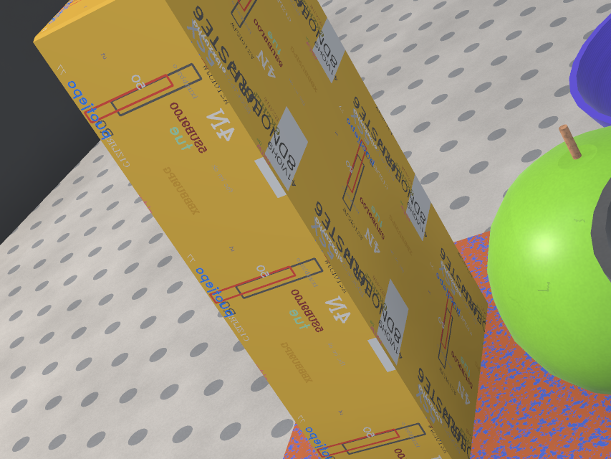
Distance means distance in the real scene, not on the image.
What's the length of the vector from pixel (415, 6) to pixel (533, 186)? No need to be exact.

About 44 cm.

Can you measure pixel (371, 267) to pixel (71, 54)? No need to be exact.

About 11 cm.

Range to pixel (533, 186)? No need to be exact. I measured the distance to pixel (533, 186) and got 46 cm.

46 cm.

